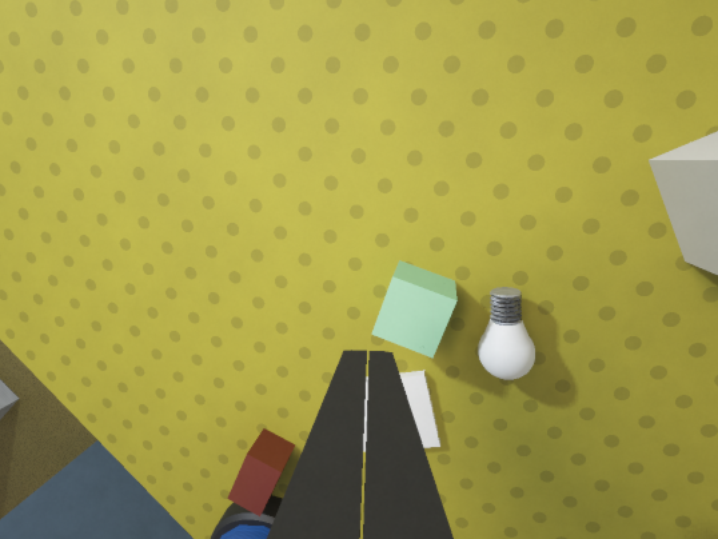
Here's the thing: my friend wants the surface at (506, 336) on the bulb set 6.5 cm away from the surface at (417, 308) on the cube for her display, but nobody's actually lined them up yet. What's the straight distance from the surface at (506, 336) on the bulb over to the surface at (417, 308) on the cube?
The distance from the surface at (506, 336) on the bulb to the surface at (417, 308) on the cube is 5.2 cm.

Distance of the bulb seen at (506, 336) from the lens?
The camera depth at the bulb seen at (506, 336) is 21.7 cm.

